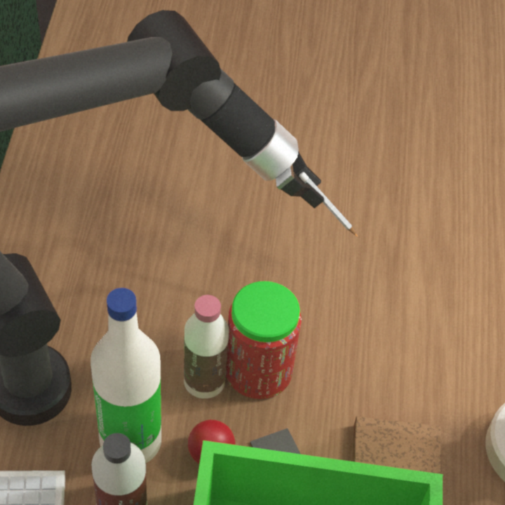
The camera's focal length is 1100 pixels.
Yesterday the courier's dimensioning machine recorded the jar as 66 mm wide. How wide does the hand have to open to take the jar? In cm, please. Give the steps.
Real span ≈ 6.6 cm (your figure)
Answer: 6.6 cm
